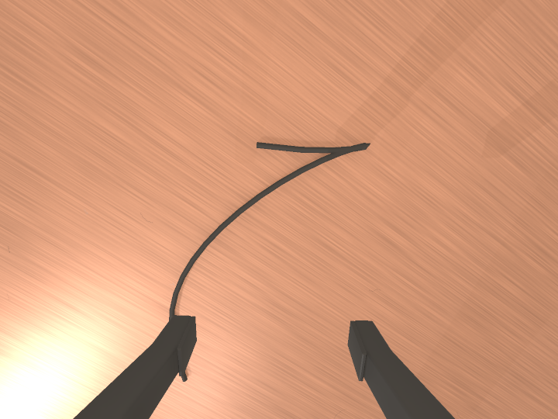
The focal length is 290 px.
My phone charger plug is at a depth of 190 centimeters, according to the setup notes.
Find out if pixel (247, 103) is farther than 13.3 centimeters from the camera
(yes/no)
Yes.

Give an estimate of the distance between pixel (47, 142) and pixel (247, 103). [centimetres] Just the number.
11.7

